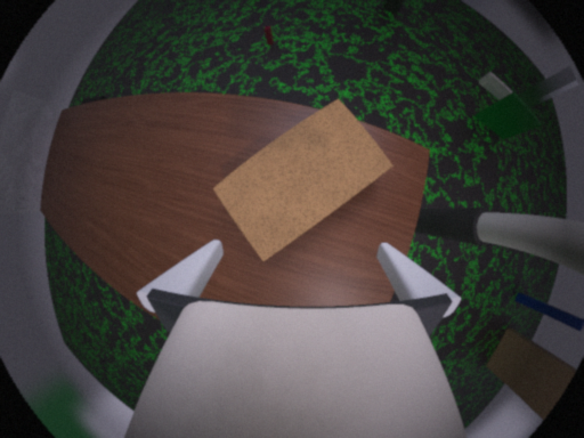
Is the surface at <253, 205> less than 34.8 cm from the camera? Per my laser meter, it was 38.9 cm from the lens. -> No.
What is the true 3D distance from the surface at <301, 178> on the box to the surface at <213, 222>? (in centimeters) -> 27.3
